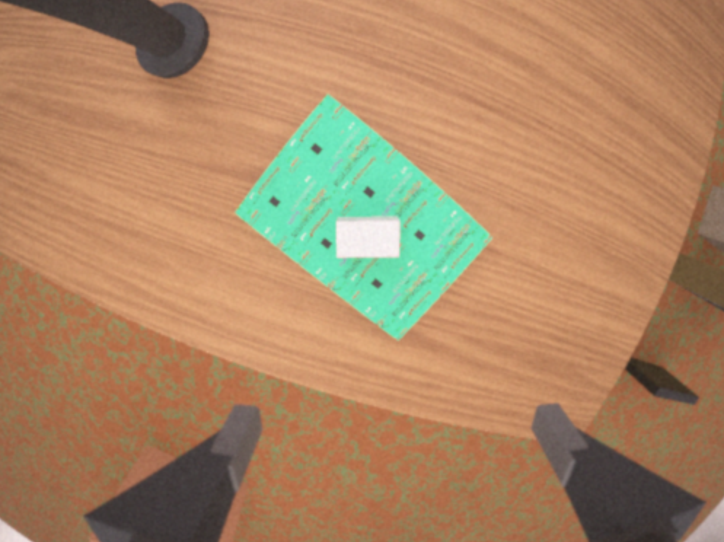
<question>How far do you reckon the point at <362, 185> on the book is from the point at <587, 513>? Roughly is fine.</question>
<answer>Approximately 0.35 m.</answer>
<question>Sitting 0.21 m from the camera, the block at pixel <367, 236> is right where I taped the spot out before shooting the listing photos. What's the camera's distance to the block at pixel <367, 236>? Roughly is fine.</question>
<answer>0.21 m.</answer>
